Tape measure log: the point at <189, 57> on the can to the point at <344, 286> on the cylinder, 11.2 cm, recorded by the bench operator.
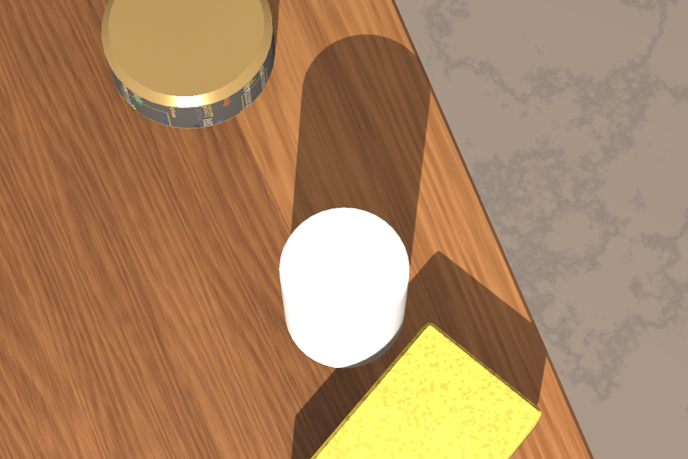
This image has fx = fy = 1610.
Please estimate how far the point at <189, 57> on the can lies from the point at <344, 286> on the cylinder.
11.2 cm
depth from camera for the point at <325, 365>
57.3 cm
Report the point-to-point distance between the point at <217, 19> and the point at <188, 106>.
3.5 cm
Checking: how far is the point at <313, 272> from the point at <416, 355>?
4.9 cm
